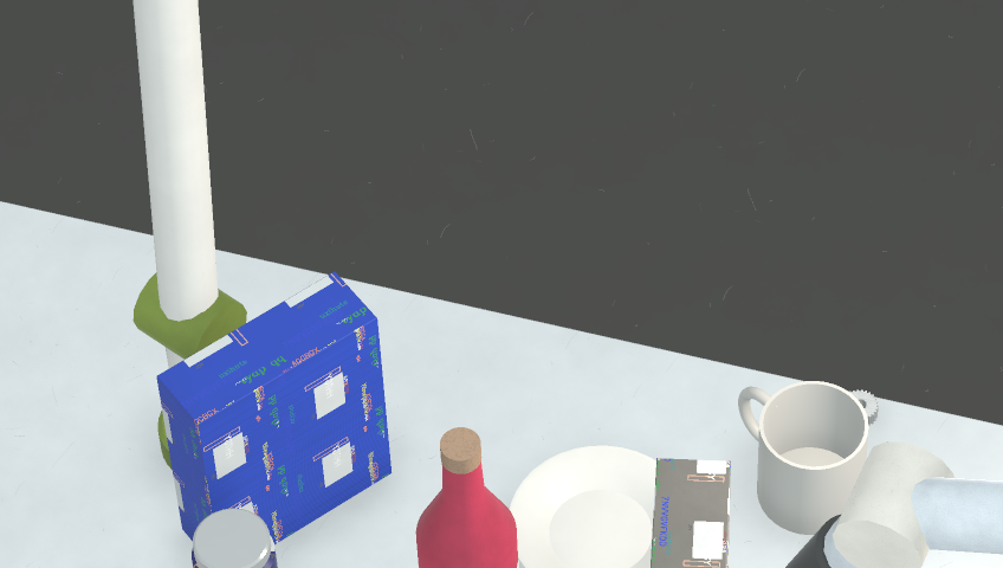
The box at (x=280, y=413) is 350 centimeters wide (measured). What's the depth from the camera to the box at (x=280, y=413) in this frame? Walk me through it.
350 centimeters can't be right, so I'll go by the picture.
Physical size ≈ 19.2 cm
Edges: (175, 484), (381, 362)
Size in the image = √((381 - 175)² + (484 - 362)²) = 239 px
Focal length ≈ 3980 px
Depth = focal length × physical size / size in the image = 3980 × 19.2 / 239 = 319.7 cm
